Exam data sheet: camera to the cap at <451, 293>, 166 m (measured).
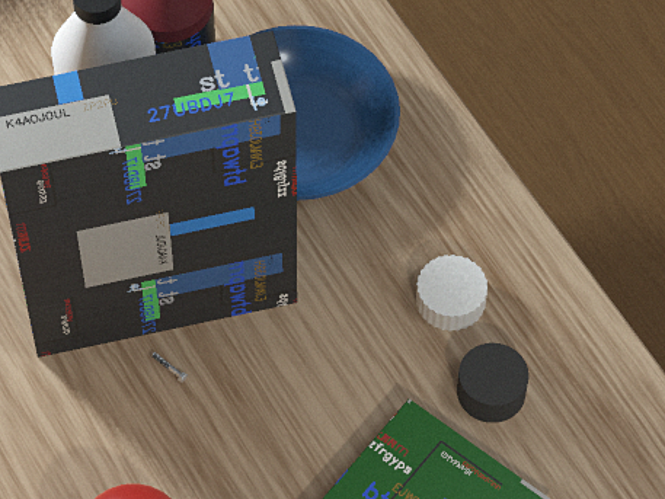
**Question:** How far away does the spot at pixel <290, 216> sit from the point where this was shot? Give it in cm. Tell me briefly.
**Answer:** 158 centimetres.

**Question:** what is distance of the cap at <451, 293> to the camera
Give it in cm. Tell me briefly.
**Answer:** Roughly 166 centimetres. The 166 m figure must have the wrong number or unit.

